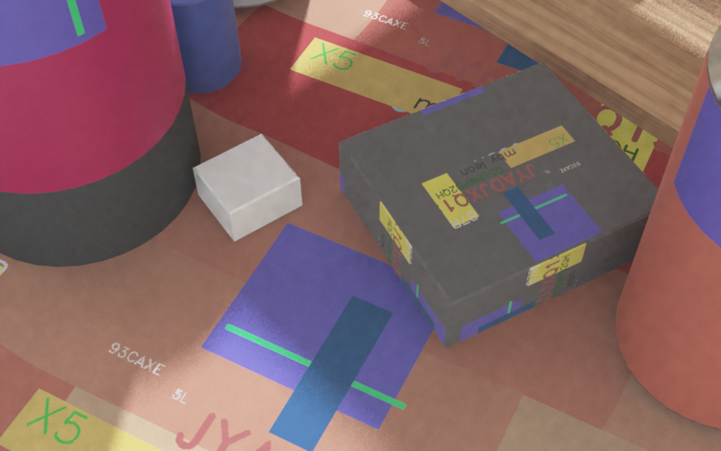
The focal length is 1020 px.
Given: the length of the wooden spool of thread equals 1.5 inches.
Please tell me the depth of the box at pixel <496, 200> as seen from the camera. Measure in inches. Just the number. 13
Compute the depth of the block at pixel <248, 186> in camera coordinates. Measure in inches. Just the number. 13.7
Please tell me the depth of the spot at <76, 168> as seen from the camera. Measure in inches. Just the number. 12.3
